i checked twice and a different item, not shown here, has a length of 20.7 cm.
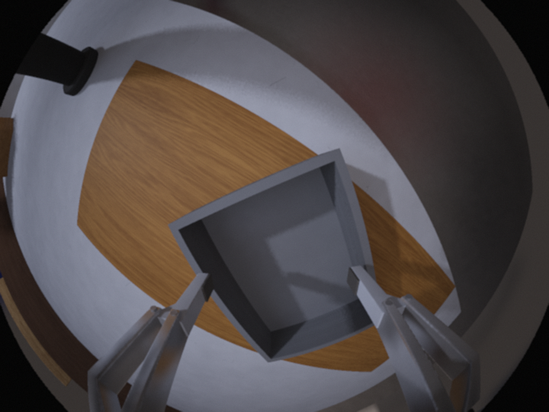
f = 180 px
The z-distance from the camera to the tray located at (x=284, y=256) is 17.4 cm.
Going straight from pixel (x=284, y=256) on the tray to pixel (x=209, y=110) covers 16 cm.
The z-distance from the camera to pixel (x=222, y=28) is 12.7 cm.
